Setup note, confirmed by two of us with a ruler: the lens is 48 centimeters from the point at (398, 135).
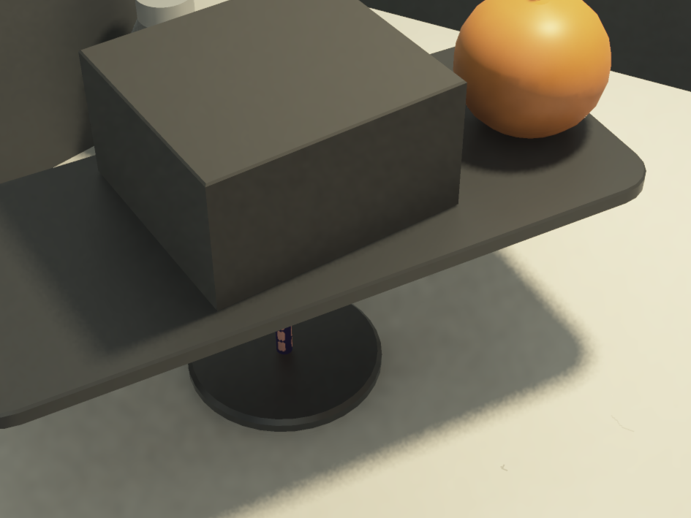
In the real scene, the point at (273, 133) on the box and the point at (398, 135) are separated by 5 centimeters, point to point.
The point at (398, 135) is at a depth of 48 centimeters.
